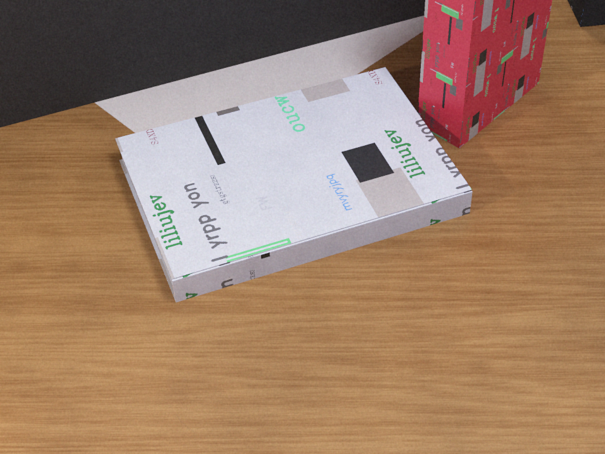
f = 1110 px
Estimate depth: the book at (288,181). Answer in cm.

69 centimetres

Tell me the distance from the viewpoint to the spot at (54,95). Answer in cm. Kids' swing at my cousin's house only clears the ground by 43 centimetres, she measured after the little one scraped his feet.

76 centimetres

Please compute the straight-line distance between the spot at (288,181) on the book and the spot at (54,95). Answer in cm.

19 centimetres

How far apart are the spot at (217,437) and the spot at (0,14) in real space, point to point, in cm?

31 centimetres

